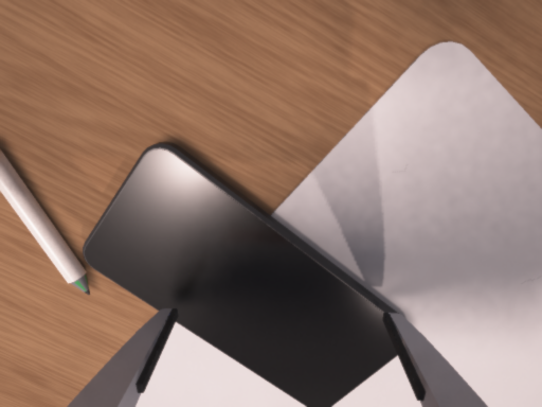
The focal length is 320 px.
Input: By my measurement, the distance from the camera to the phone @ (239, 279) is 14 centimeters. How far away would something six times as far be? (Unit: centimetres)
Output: 84 cm.
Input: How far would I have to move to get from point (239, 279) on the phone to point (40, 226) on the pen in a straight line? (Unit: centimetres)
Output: ~9.1 cm.
